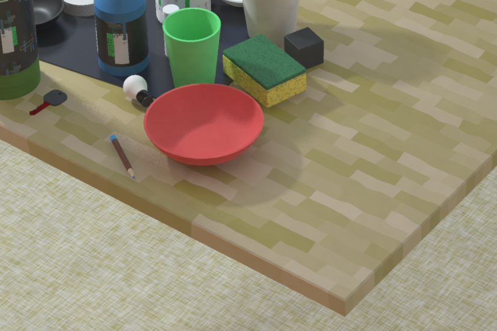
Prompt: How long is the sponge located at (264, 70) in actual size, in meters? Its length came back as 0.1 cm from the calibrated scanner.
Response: That 0.1 cm doesn't fit this picture. I'd estimate 0.1 meters.

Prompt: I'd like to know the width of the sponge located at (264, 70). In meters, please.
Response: 0.07 meters

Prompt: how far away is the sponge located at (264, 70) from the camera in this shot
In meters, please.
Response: 2.41 meters

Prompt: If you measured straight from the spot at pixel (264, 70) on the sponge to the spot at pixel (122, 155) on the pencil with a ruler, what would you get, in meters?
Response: 0.22 meters

